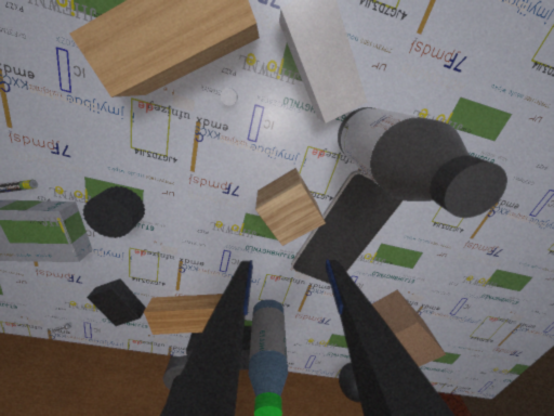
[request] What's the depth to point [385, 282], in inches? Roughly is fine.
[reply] 14 inches
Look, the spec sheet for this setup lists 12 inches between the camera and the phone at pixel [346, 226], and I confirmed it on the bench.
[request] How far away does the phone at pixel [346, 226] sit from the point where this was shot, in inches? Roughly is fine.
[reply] 12 inches
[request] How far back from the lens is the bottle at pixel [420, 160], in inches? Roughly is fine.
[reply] 5 inches
